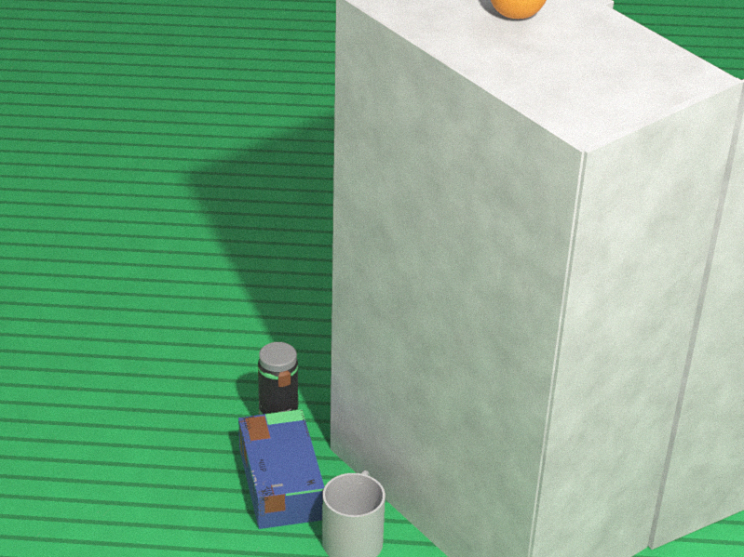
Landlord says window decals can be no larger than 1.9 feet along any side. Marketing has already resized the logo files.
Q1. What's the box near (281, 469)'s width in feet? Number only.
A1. 0.3

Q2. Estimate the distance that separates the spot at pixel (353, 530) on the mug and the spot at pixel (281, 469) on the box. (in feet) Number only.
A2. 0.5

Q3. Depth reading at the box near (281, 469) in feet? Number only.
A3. 7.9

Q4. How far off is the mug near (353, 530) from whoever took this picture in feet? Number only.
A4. 7.6

